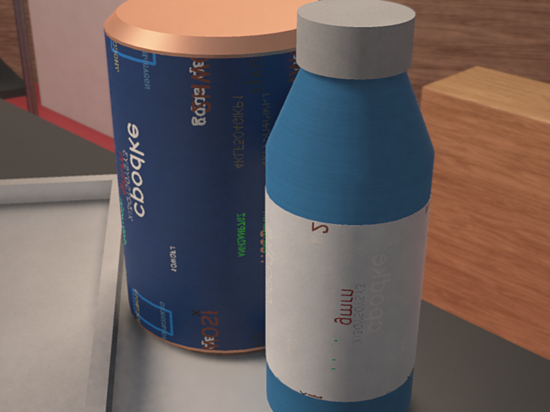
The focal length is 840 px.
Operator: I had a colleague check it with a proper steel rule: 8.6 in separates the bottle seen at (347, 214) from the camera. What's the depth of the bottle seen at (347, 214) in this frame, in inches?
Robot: It's 8.6 in away.
